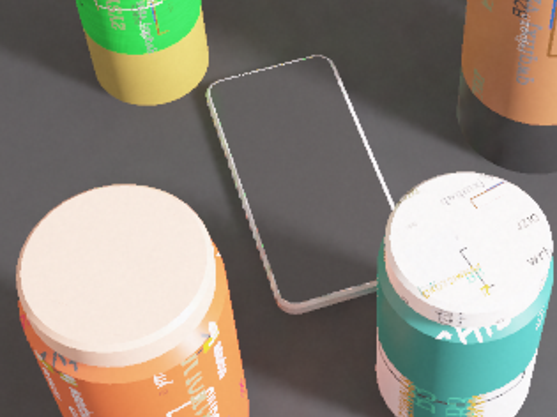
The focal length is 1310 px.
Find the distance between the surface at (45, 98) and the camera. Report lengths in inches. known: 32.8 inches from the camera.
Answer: 32.8 inches.
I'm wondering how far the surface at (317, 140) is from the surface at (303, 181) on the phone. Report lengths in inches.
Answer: 1.2 inches.
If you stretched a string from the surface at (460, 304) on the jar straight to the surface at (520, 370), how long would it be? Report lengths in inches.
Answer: 3.2 inches.
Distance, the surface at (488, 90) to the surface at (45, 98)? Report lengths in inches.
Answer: 11.1 inches.
